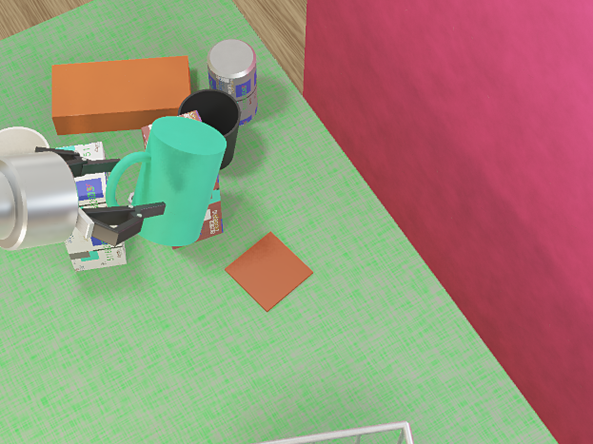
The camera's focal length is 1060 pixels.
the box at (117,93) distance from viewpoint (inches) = 58.1
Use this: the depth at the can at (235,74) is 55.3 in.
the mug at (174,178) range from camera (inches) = 40
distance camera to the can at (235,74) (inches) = 55.3
